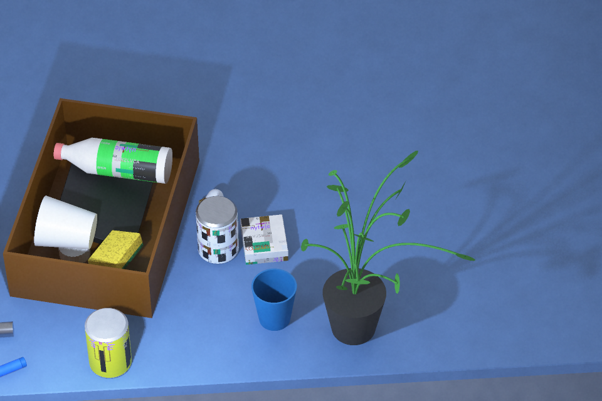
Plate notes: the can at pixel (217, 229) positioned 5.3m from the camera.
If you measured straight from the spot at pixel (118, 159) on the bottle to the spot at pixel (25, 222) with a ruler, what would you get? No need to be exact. 0.3m
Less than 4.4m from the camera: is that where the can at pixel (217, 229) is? no
